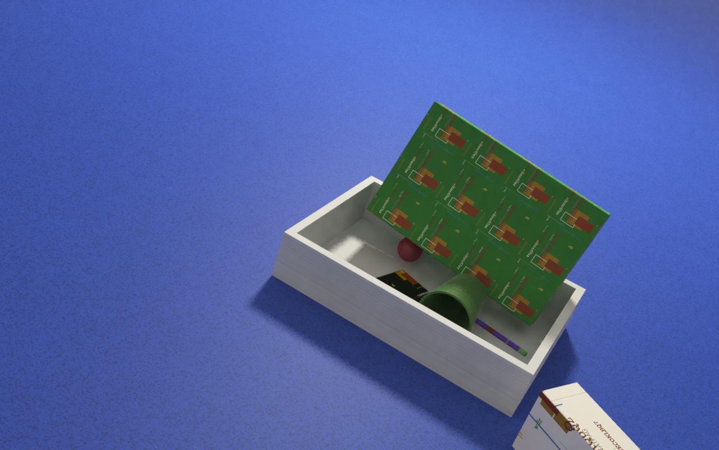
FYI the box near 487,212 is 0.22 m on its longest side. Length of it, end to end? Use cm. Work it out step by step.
Physical size = 22.0 cm (given)
So the length is 22.0 cm.
